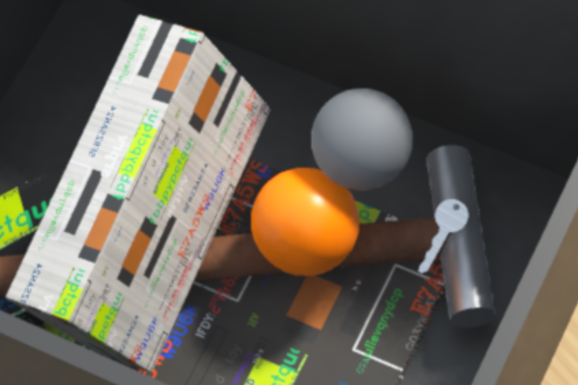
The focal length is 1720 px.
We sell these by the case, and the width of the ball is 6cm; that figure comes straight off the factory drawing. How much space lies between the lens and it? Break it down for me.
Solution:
Real size = 6.0 cm (given)
Endpoints: (312, 139), (411, 139)
Size in pixels = 411 - 312 = 99 px
Distance from the camera = focal length × real size / size in pixels = 1720 × 6.0 / 99 = 104.2 cm
